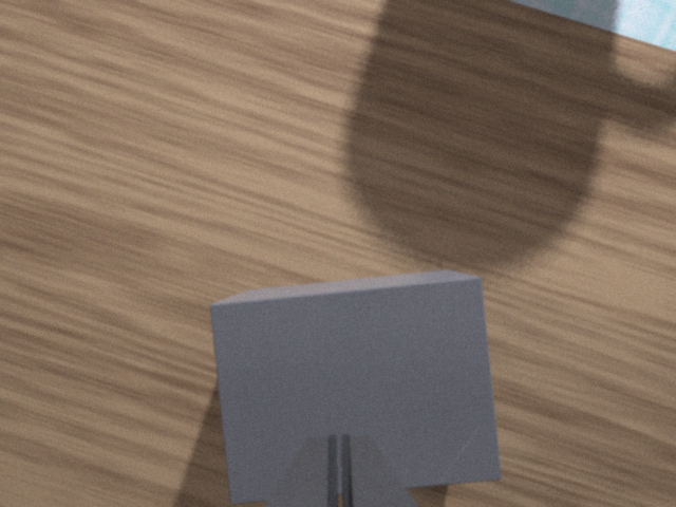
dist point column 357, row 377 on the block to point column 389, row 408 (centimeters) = 1.3
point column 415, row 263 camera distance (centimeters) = 23.8
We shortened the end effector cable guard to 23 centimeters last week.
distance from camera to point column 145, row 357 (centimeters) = 24.1
